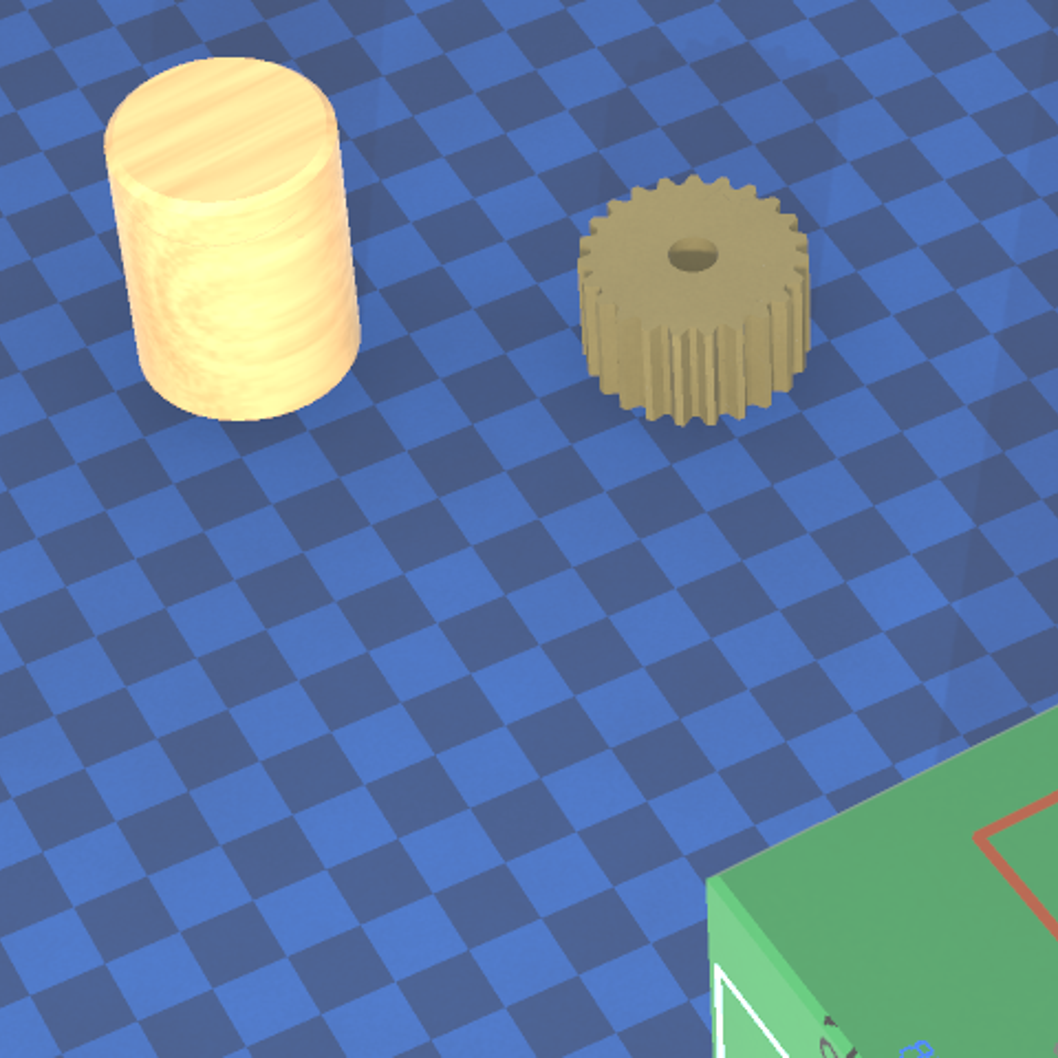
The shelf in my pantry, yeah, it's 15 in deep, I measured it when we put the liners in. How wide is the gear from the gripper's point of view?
Approximately 1.4 in.
